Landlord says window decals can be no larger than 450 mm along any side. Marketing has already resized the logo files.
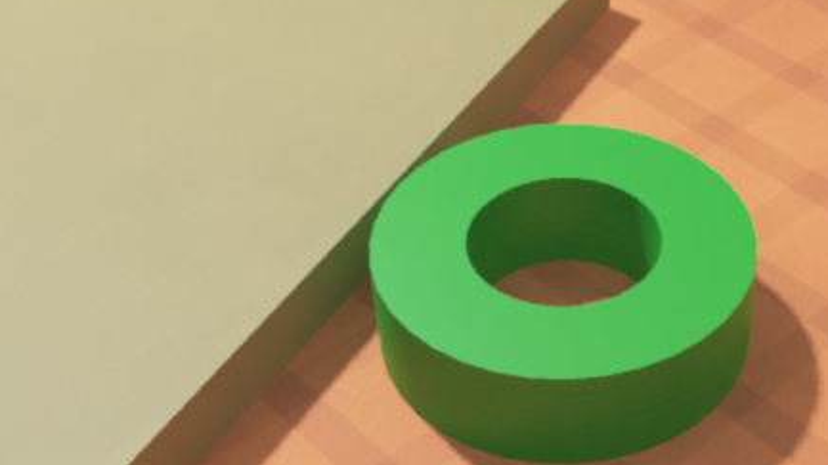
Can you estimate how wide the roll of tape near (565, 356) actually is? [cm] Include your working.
Distance ≈ 24.7 cm
Opposite edges: (373, 293), (754, 293)
Size in pixels = 754 - 373 = 381 px
Focal length ≈ 1580 px
Actual size = distance * size in pixels / focal length = 24.7 * 381 / 1580 = 6.0 cm
